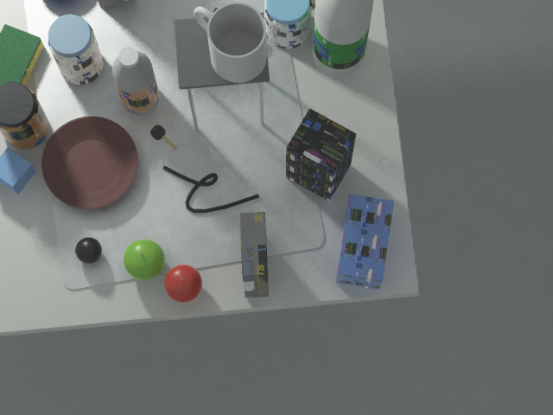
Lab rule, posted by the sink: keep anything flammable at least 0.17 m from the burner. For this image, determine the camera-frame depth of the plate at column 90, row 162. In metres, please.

It's 2.36 m away.

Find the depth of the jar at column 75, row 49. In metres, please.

2.26 m, roughly.

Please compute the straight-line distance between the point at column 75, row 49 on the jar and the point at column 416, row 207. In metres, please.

My estimate is 1.24 m.

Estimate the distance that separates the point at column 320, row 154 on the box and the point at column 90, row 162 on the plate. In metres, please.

My estimate is 0.41 m.

